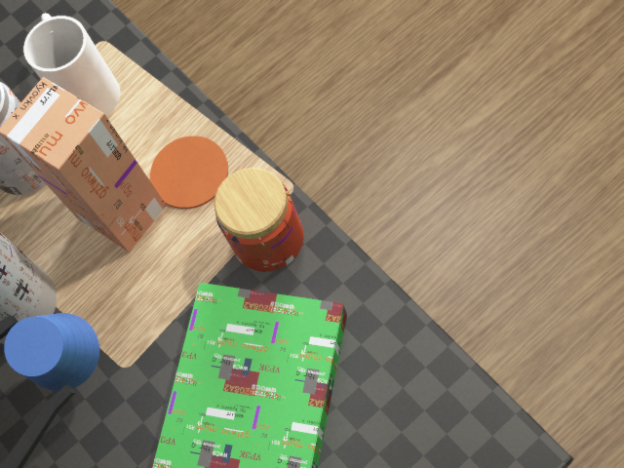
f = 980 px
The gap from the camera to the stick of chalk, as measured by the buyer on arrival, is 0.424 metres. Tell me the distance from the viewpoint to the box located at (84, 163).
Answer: ~0.876 metres
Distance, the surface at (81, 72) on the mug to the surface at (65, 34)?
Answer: ~0.062 metres
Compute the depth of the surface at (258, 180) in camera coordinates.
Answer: ~0.927 metres
